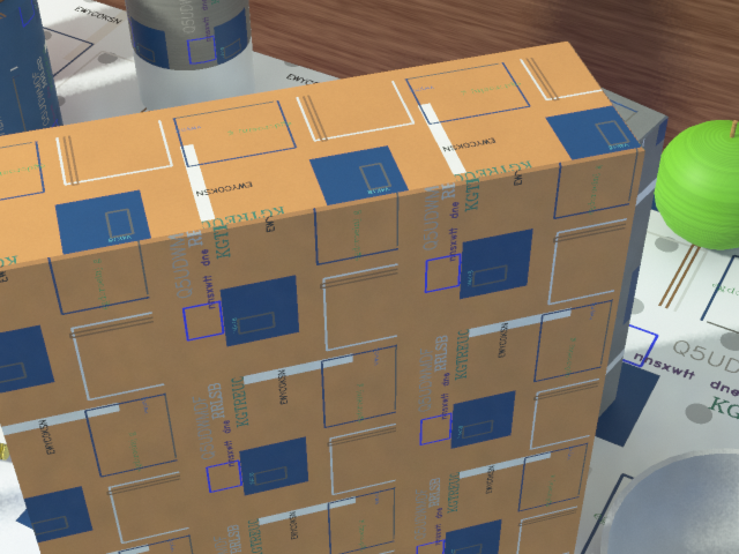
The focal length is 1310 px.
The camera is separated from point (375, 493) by 42 centimetres.
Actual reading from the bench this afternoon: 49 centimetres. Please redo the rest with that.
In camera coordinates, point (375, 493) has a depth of 49 centimetres.
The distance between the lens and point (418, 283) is 42 centimetres.
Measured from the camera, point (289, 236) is 39.1 centimetres away.
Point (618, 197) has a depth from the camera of 41.9 centimetres.
